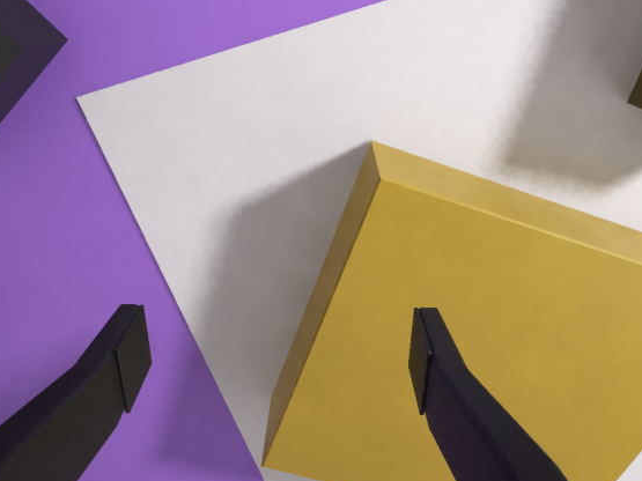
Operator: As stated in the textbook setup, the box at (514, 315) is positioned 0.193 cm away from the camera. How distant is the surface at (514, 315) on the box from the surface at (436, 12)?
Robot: 0.114 m
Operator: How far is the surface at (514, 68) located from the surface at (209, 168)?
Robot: 0.125 m
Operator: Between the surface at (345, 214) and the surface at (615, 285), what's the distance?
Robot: 0.103 m
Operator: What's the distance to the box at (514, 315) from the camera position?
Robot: I think there's been a mix-up: it looks like 0.193 m, not 0.193 cm.
